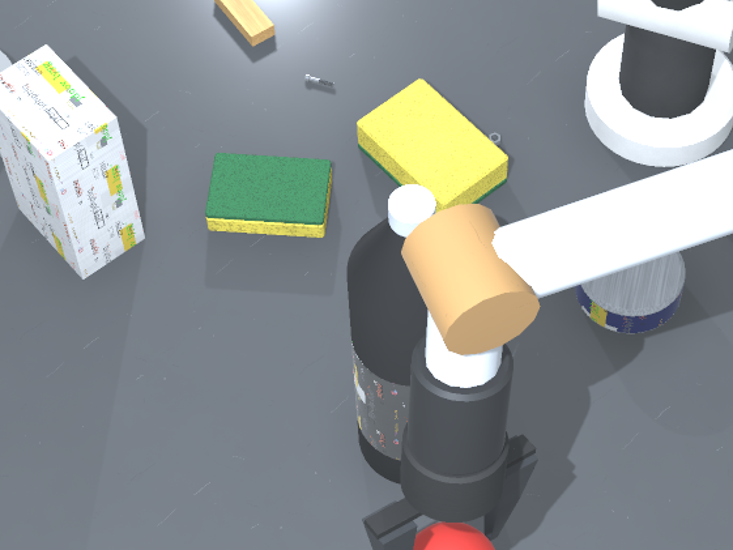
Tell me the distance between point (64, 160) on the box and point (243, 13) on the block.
Roughly 0.31 m

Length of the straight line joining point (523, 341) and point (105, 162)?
Roughly 0.35 m

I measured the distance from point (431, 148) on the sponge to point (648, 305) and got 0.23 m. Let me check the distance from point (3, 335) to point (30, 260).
Roughly 0.07 m

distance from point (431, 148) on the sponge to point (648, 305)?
0.23 m

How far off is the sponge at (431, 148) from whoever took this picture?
Roughly 1.59 m

